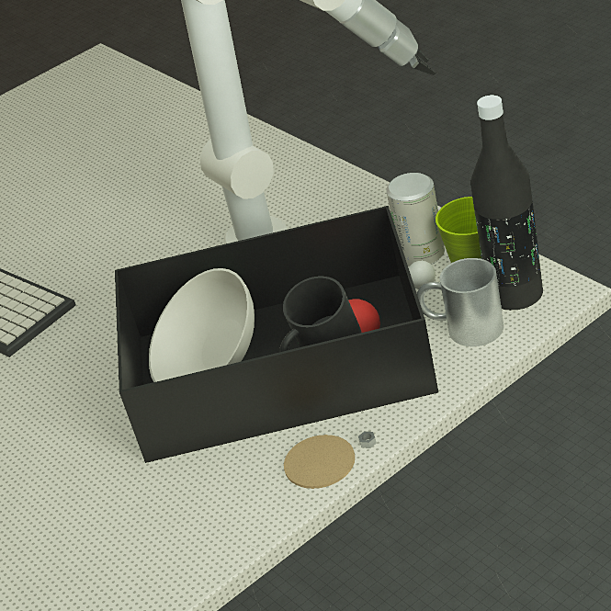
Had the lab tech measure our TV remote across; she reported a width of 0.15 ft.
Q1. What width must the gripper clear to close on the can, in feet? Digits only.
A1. 0.2

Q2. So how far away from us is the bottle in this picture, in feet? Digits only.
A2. 6

